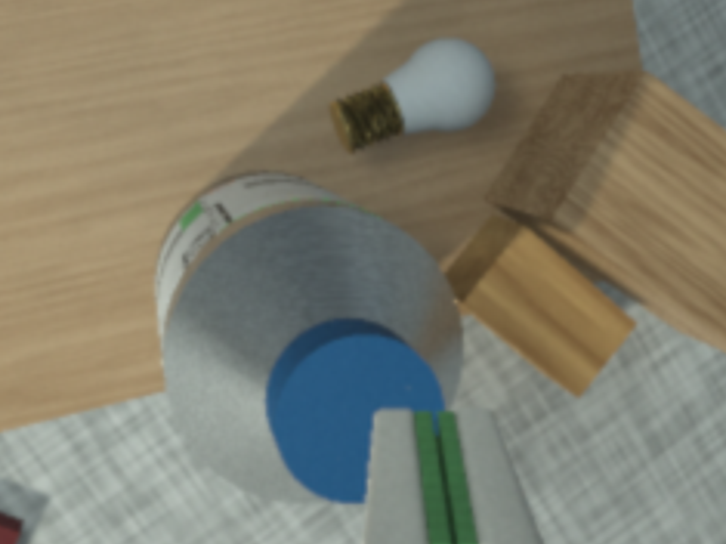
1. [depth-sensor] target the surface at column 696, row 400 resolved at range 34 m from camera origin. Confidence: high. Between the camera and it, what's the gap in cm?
About 34 cm, going by the photo. Is 34 m a typo?
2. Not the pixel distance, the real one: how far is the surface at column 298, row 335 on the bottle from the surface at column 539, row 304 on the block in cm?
12.6 cm
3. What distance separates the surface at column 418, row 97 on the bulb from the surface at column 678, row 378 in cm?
13.9 cm
